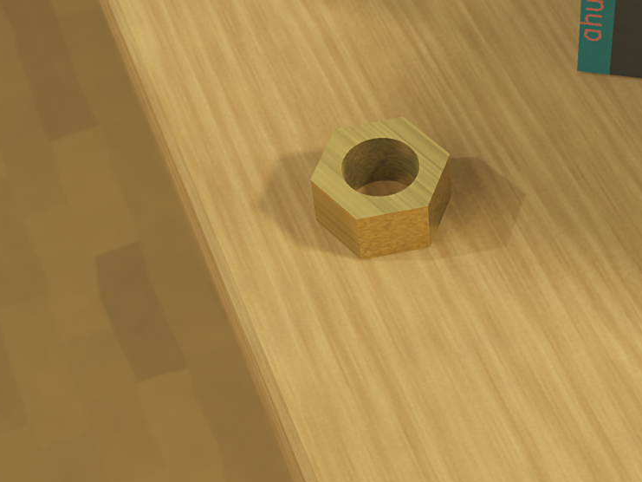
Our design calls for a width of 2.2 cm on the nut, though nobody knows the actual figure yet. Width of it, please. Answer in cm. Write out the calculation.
Distance ~ 32.6 cm
Endpoints: (313, 200), (450, 176)
Span in the image = sqrt((450 - 313)**2 + (200 - 176)**2) = 139 px
Focal length ~ 1560 px
Real span = distance * span in the image / focal length = 32.6 * 139 / 1560 = 2.9 cm
